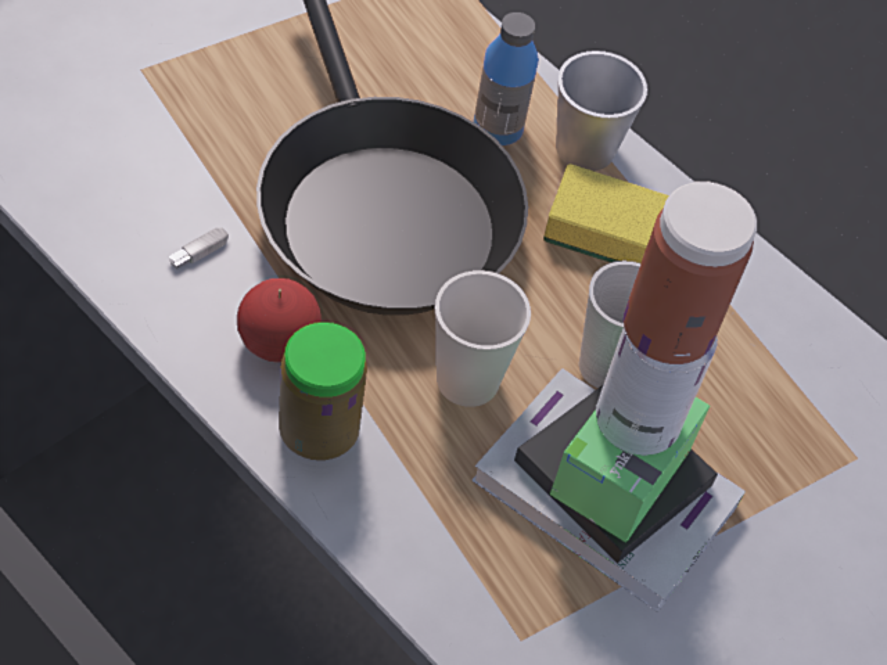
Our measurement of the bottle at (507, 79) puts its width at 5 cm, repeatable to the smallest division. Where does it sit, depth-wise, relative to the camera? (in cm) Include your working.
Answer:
Physical size = 5.0 cm (as stated)
Edges: (482, 72), (532, 83)
Apparent size = √((532 - 482)² + (83 - 72)²) = 51 px
Focal length ≈ 1620 px
Depth = focal length × physical size / apparent size = 1620 × 5.0 / 51 = 158.8 cm
